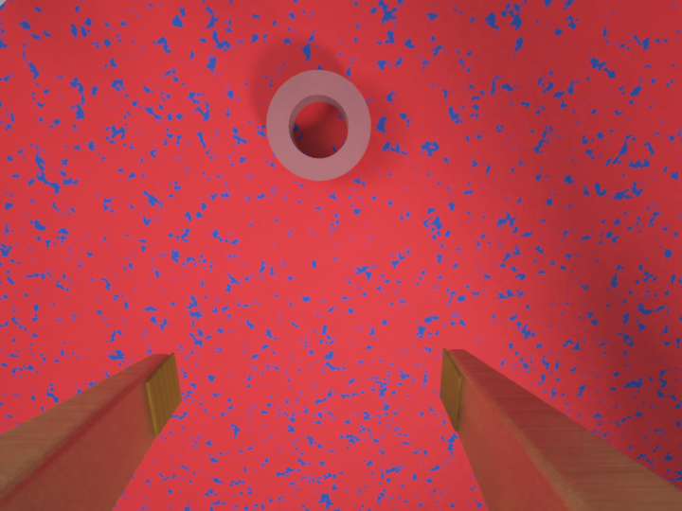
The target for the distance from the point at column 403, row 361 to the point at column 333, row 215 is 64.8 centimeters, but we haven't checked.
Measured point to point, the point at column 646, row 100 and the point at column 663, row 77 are 1.4 centimeters apart.
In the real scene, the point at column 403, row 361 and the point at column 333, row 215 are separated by 11.3 centimeters, point to point.
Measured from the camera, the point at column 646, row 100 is 19.7 centimeters away.
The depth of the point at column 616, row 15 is 18.6 centimeters.
